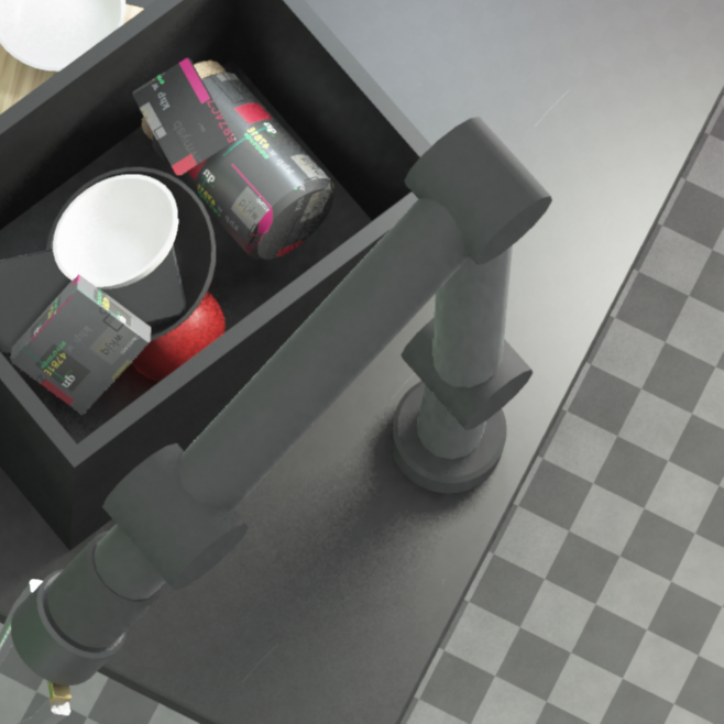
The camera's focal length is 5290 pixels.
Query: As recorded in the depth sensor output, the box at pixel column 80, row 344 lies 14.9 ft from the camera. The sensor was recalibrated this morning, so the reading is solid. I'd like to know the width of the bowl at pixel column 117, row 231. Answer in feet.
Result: 0.4
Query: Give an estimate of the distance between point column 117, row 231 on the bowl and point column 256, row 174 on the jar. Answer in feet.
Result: 0.4
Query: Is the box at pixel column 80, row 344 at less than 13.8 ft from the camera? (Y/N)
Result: N.
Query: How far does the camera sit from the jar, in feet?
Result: 15.1
